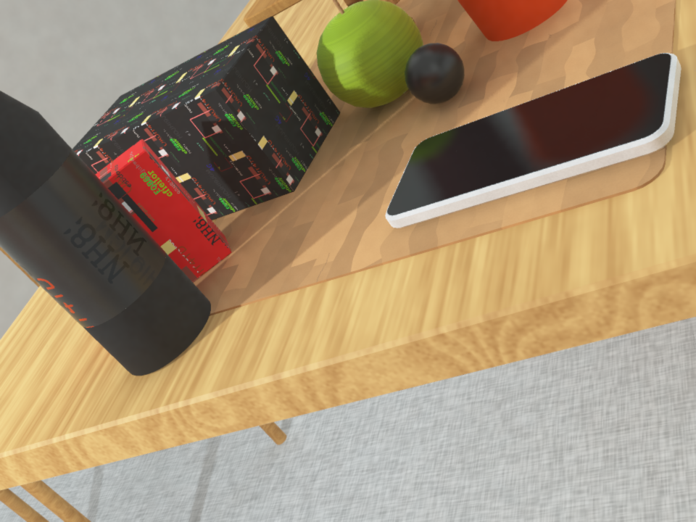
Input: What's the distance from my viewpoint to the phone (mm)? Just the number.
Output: 395
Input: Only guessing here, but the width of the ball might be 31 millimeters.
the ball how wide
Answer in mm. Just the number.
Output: 34
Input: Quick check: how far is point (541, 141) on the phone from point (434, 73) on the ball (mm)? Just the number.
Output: 114
